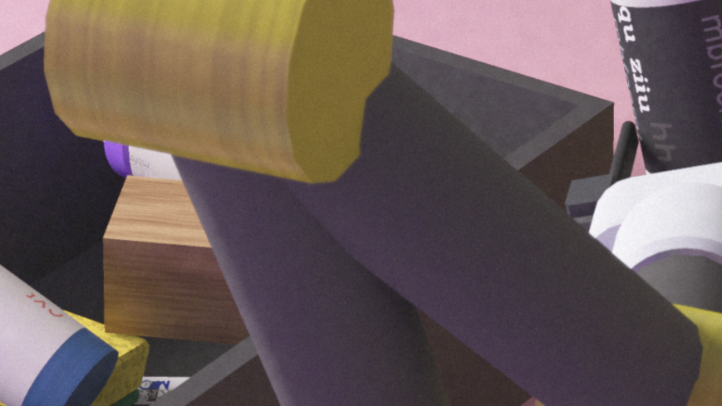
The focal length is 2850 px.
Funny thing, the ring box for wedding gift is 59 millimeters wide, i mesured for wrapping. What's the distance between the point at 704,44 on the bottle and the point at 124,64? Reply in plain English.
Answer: Straight-line distance, the point at 704,44 on the bottle to the point at 124,64: 438 millimeters.
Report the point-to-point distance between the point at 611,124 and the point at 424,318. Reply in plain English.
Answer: Straight-line distance, the point at 611,124 to the point at 424,318: 143 millimeters.
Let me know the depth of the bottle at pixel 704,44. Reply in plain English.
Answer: The z-distance from the camera to the bottle at pixel 704,44 is 1075 millimeters.
